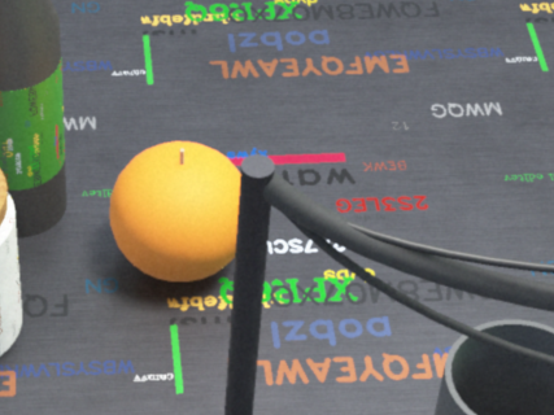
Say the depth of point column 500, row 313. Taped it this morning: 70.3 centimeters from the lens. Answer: 70.3 centimeters
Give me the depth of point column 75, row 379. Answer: 66.2 centimeters
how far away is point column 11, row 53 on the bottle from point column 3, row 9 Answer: 1.8 centimeters
